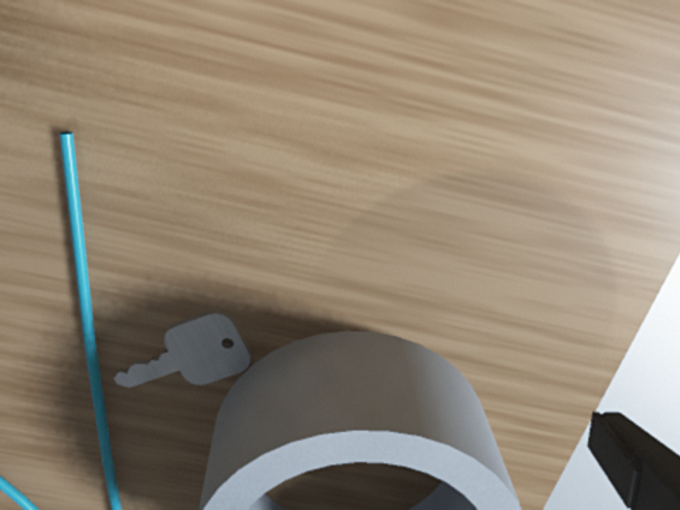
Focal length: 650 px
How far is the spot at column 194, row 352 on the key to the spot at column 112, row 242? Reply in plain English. They're about 4.4 centimetres apart.
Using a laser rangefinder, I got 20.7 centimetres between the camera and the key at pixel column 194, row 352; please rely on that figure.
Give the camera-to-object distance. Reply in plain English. The depth is 20.7 centimetres.
